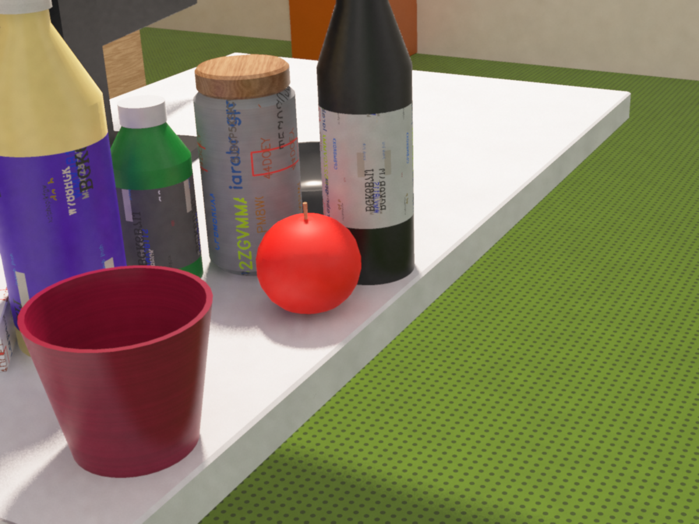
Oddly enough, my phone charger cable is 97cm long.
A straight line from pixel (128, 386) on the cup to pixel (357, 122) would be 24.2cm long.
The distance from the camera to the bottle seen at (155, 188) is 64.2cm.
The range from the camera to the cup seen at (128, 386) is 45.8cm.
